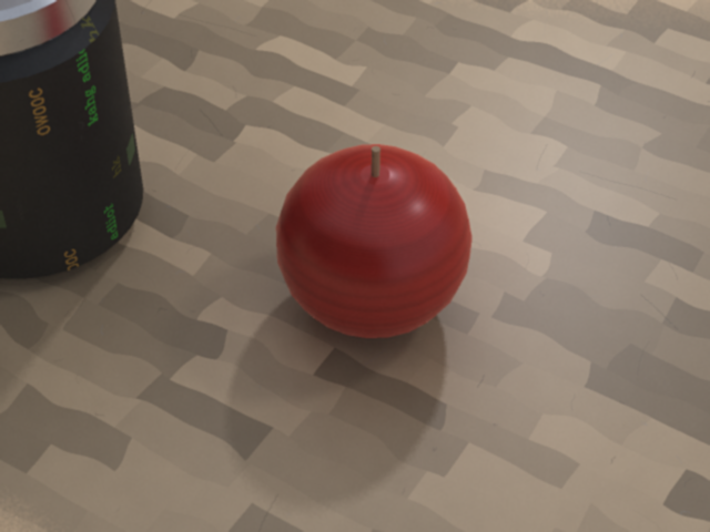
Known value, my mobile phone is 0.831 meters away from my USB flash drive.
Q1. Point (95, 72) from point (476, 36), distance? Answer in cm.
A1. 19

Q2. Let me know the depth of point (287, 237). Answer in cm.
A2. 39.5

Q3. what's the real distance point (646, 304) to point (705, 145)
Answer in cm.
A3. 8.5

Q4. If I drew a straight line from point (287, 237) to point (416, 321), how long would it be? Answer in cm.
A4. 4.6

